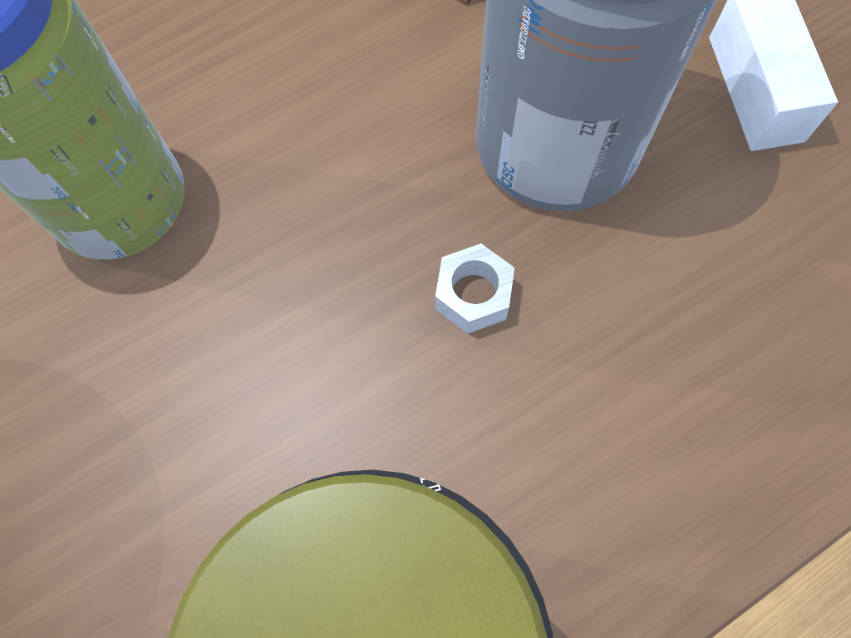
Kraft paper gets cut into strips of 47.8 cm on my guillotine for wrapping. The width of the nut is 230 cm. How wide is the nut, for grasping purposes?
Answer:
About 3.2 cm, going by the photo. Is 230 cm a typo?
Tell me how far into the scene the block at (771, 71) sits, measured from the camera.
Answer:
34.3 cm
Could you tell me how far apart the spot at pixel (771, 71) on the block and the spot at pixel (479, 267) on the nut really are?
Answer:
15.9 cm
